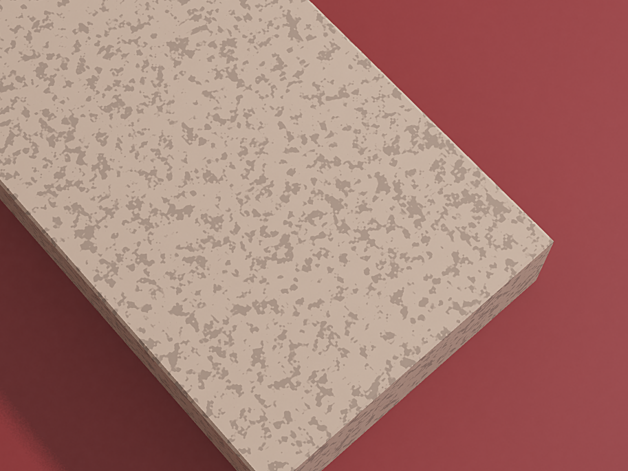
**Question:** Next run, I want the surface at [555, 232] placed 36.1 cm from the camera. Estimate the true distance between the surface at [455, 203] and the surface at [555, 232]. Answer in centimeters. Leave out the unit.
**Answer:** 4.6

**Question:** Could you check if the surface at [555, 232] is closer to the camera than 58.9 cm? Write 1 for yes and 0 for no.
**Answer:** 1

